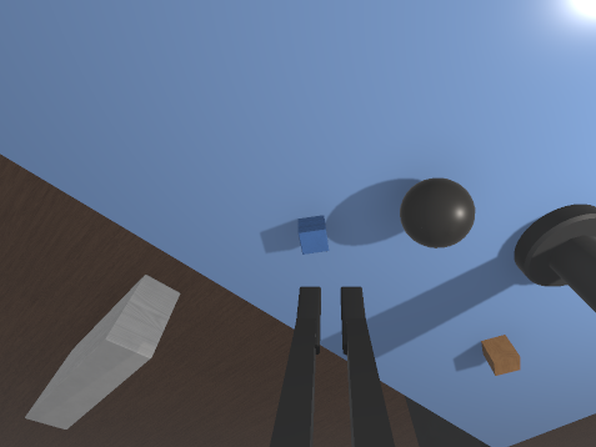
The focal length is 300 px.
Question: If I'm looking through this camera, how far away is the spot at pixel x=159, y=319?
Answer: 142 centimetres.

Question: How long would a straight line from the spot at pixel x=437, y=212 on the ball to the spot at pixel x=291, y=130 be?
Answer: 12.5 centimetres.

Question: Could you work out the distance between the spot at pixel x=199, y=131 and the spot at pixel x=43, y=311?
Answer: 194.6 centimetres.

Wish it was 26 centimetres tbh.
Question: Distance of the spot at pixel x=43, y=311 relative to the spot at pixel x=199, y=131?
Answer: 194.6 centimetres.

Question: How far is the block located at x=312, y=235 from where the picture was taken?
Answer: 25.5 centimetres.

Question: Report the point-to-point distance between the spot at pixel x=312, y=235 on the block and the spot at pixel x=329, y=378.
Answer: 206.9 centimetres.

